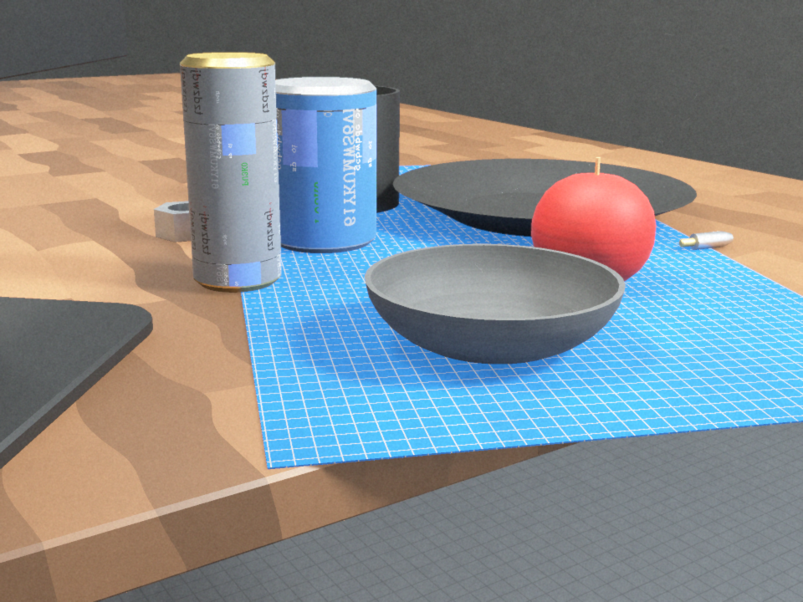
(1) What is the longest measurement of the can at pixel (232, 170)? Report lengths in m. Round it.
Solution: 0.14 m
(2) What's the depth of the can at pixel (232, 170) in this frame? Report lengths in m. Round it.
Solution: 0.54 m
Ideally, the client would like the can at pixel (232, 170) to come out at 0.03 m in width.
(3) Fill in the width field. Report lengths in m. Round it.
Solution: 0.05 m
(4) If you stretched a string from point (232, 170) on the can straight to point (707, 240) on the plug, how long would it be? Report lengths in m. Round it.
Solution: 0.33 m
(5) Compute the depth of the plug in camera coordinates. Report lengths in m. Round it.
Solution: 0.67 m
